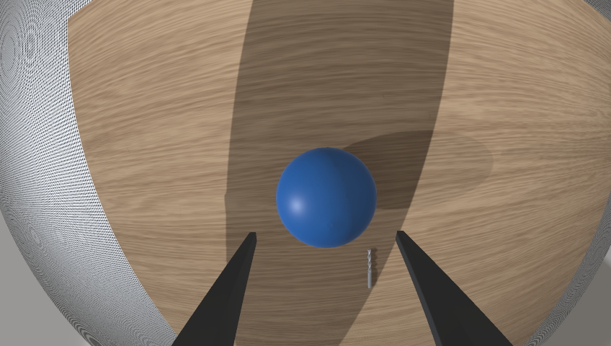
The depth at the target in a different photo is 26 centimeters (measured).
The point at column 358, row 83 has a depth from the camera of 16.4 centimeters.
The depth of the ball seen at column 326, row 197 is 12.6 centimeters.
